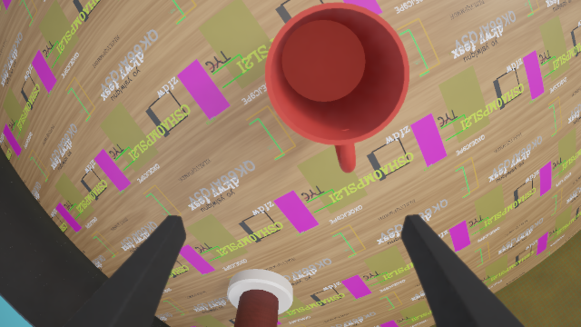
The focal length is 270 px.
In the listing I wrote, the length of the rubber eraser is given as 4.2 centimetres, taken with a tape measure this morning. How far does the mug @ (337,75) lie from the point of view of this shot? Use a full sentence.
The camera sees the mug @ (337,75) at a depth of 22 centimetres.
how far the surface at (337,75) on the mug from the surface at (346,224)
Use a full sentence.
The segment joining the surface at (337,75) on the mug and the surface at (346,224) has a length of 16.3 centimetres.
